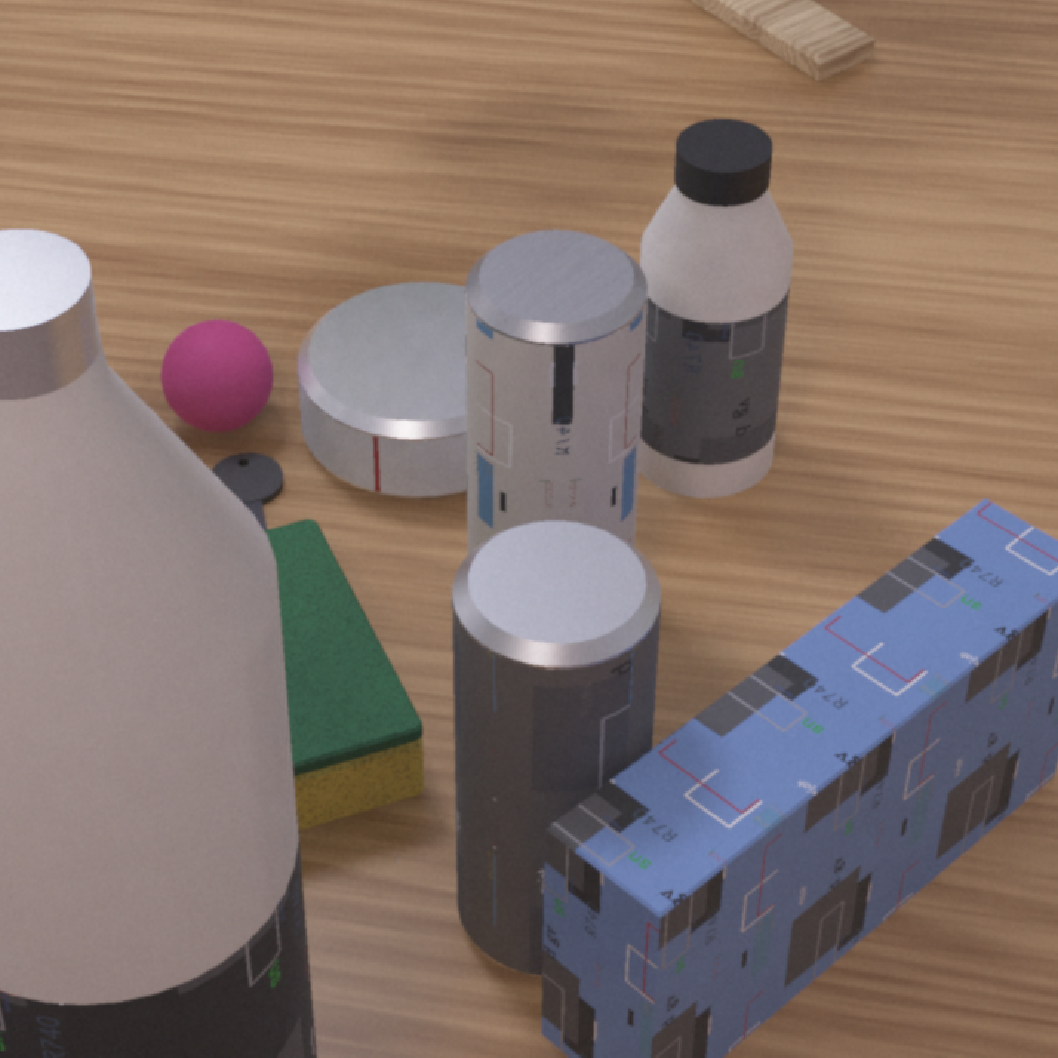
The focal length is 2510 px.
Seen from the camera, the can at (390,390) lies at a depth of 85.2 centimetres.
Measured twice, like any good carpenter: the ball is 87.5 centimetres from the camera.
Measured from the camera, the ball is 87.5 centimetres away.
